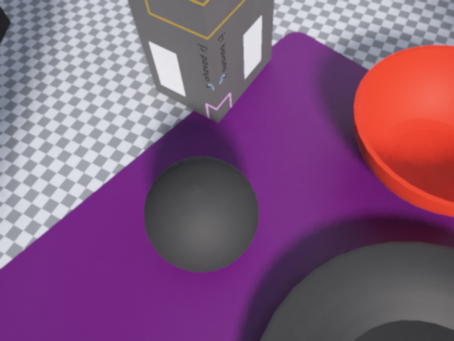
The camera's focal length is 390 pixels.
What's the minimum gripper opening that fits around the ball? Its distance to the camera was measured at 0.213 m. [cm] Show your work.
Depth ≈ 21.3 cm, as given
Edge pixels: (144, 214), (257, 214)
Size in pixels = 257 - 144 = 113 px
Physical size = depth × size in pixels / focal length = 21.3 × 113 / 390 = 6.2 cm
